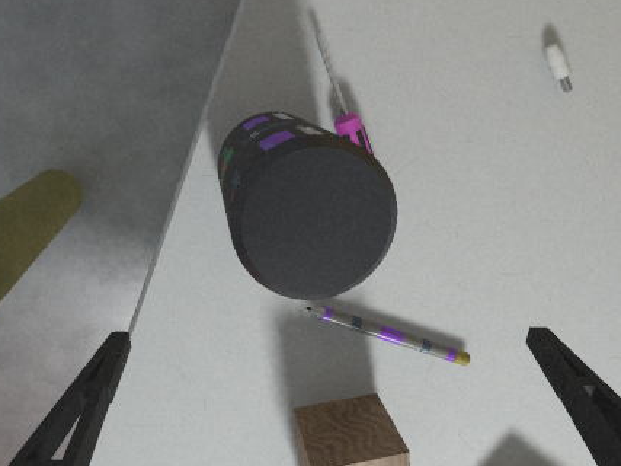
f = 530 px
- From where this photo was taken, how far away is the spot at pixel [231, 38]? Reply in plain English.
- Relative to the camera, the spot at pixel [231, 38] sits at a depth of 0.287 m.
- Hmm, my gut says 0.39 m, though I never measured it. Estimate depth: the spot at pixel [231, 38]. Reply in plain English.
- The depth at the spot at pixel [231, 38] is 0.287 m.
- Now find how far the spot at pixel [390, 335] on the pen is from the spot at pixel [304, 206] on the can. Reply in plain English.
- The vector from the spot at pixel [304, 206] on the can to the spot at pixel [390, 335] on the pen has a length of 0.183 m.
